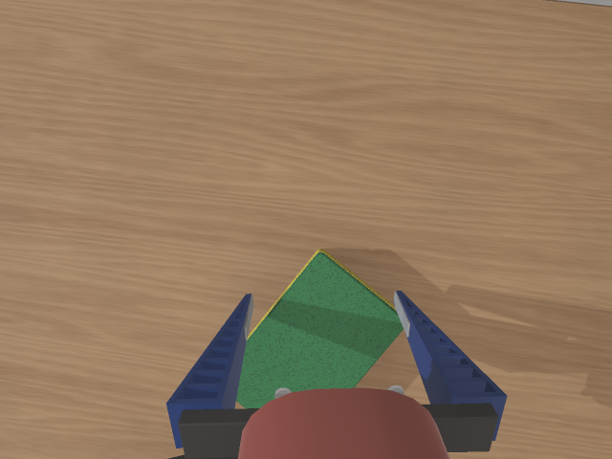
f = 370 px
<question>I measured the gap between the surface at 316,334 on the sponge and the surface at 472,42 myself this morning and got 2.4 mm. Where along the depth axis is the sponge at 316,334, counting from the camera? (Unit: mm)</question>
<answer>About 190 mm.</answer>
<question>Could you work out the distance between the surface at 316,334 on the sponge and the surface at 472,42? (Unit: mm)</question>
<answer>2.4 mm can't be right. It looks like about 179 mm.</answer>
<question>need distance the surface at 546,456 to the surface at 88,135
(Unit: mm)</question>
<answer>Around 325 mm, point to point.</answer>
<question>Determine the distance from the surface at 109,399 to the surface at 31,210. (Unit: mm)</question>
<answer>It's about 123 mm.</answer>
